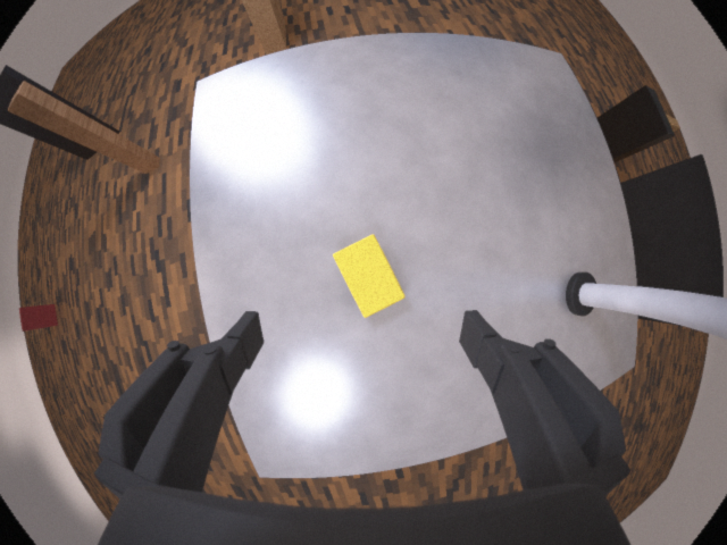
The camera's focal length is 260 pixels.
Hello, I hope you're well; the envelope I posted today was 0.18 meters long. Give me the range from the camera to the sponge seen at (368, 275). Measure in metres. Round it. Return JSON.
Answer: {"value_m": 0.4}
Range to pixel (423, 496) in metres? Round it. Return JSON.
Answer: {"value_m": 1.22}
